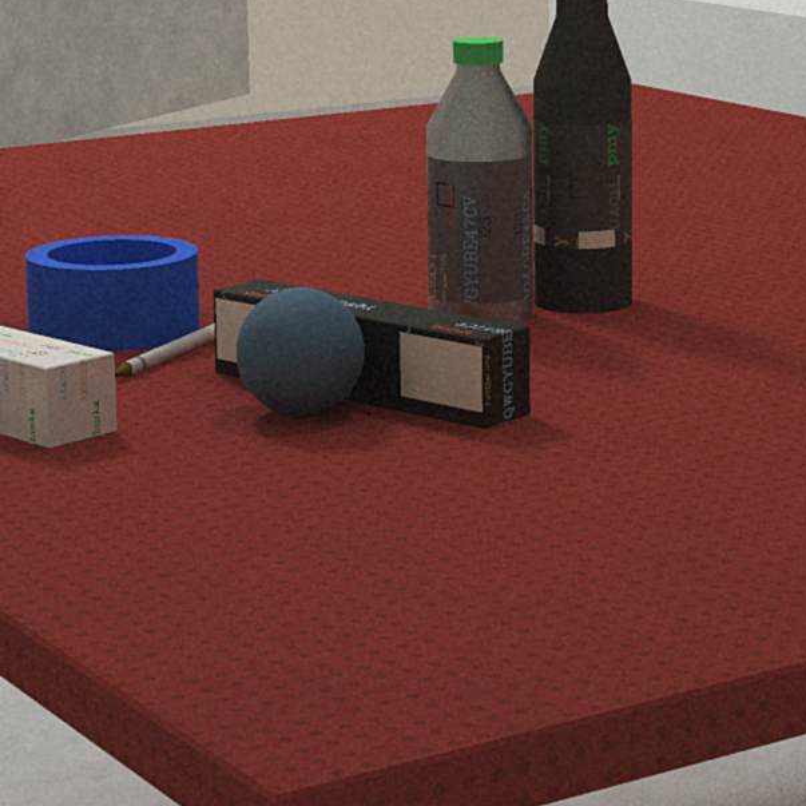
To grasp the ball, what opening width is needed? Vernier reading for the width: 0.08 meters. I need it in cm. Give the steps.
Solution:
Real size = 8.0 cm (from the question)
So the width is 8.0 cm.
